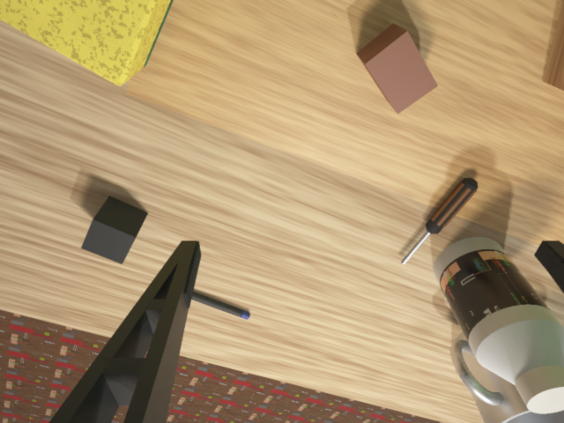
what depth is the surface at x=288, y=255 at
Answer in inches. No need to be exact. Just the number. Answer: 12
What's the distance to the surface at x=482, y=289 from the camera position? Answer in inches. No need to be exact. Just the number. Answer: 10
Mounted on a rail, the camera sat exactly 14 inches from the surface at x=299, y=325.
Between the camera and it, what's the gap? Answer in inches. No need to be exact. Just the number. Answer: 14
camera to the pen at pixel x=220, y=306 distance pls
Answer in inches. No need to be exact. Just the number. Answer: 13
